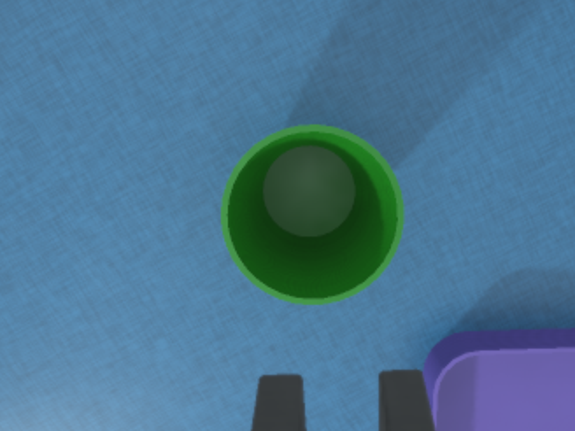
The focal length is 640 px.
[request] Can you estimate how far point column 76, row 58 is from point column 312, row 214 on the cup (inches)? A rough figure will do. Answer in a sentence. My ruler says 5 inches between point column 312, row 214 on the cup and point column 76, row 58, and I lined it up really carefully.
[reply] The answer is 5 inches.
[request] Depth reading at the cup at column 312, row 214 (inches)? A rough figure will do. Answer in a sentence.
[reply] The camera is 12 inches from the cup at column 312, row 214.
